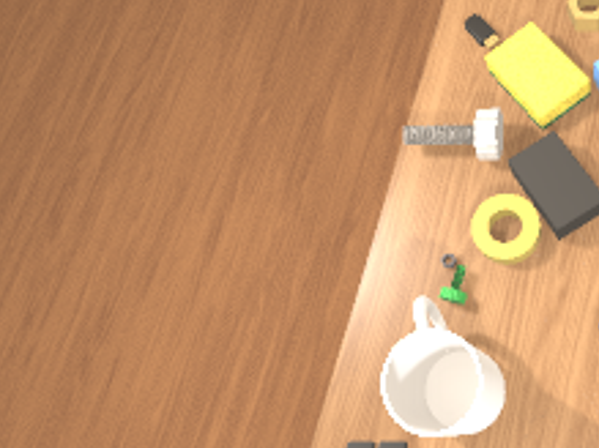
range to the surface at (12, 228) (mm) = 1846
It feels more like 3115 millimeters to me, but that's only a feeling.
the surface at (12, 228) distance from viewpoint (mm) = 1846
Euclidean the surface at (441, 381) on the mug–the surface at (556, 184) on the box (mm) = 202
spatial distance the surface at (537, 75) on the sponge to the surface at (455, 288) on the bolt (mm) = 218
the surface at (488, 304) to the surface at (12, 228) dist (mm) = 1617
